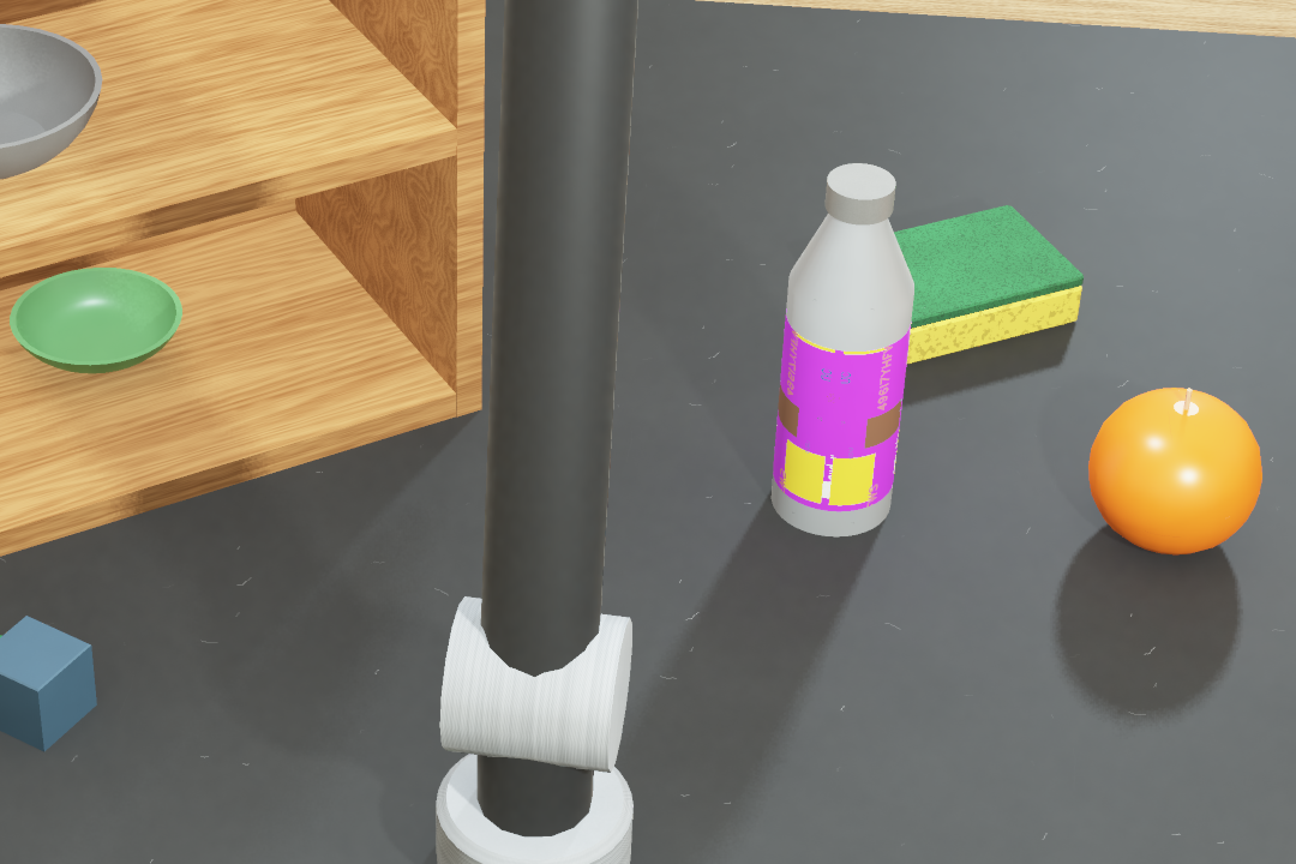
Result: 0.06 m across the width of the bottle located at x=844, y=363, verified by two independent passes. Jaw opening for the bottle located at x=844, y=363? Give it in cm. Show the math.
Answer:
Real size ≈ 6.0 cm (given)
There's nothing to calculate: the width is 6.0 cm.
